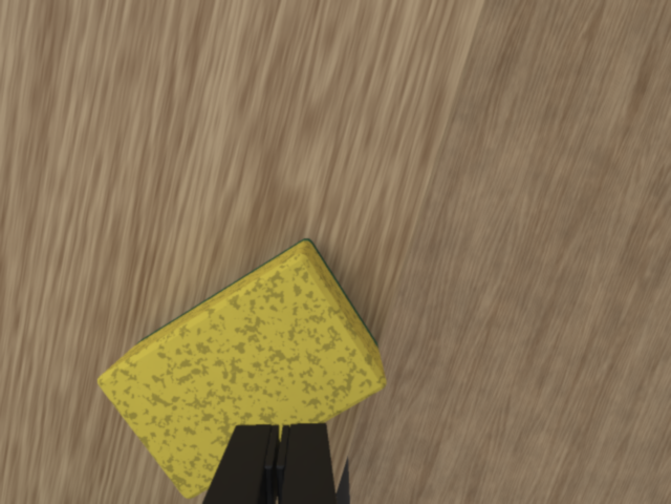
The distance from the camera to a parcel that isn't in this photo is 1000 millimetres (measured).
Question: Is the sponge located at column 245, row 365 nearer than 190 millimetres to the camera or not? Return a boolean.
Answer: true

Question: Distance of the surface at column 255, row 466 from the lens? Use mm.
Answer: 93 millimetres

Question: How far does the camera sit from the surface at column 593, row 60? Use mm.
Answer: 823 millimetres

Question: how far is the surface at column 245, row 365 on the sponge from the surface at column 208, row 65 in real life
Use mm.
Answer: 113 millimetres

